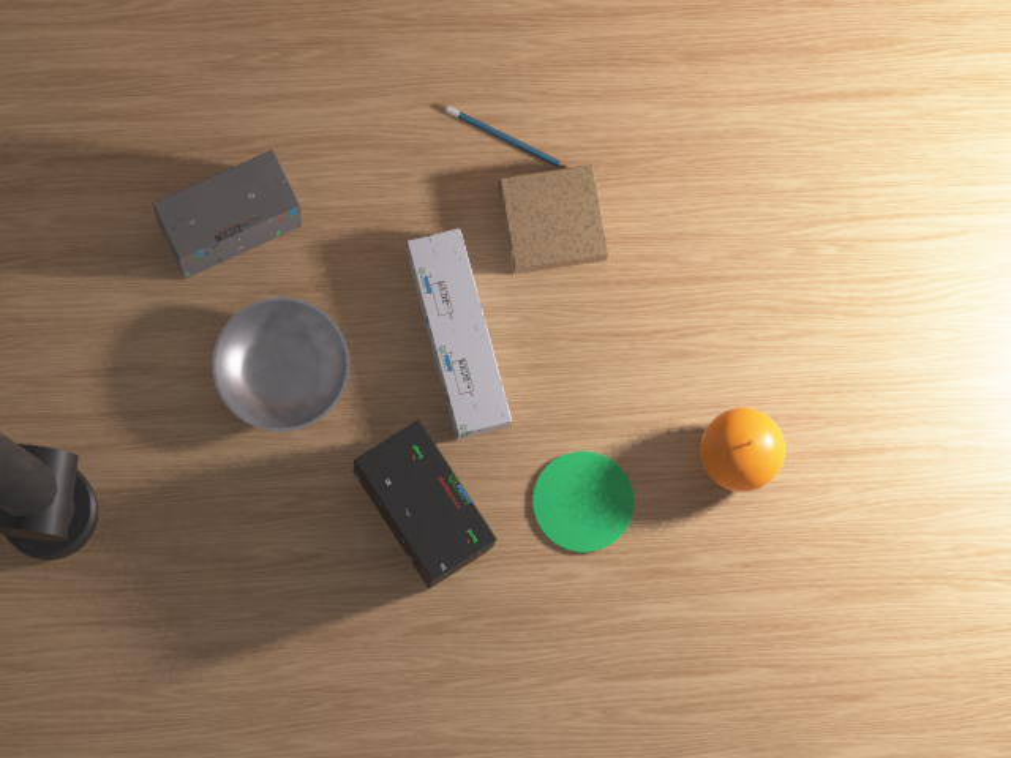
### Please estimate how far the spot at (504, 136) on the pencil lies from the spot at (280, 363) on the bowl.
0.31 meters

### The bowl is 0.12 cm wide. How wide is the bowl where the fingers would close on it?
It looks closer to 0.12 meters, so I'd double-check that 0.12 cm.

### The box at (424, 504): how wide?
0.07 meters

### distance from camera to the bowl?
2.37 meters

